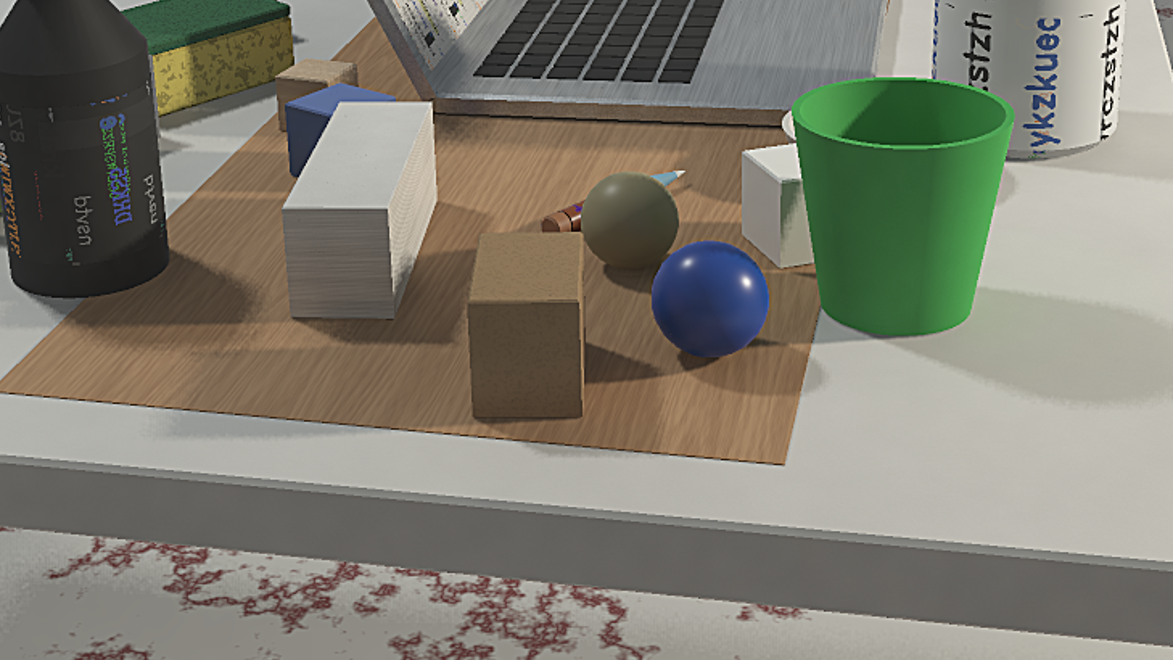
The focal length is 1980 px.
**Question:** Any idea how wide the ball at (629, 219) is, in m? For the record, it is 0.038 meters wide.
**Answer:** 0.038

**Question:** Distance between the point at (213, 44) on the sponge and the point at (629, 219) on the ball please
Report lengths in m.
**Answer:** 0.318

